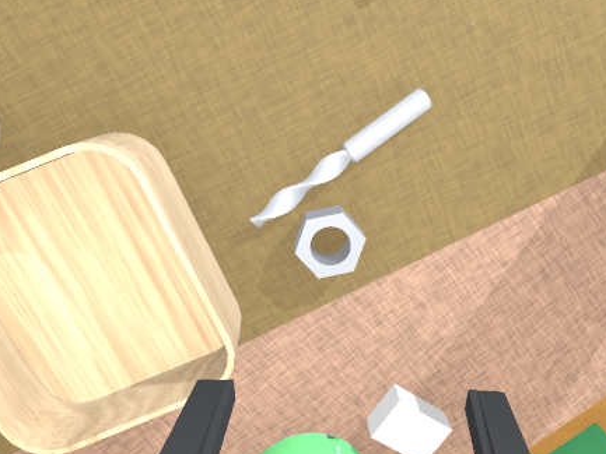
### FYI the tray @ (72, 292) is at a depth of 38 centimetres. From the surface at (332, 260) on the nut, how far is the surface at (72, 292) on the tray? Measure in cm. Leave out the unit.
17.9

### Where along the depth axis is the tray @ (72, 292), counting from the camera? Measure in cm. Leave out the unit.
38

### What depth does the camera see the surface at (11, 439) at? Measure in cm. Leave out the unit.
35

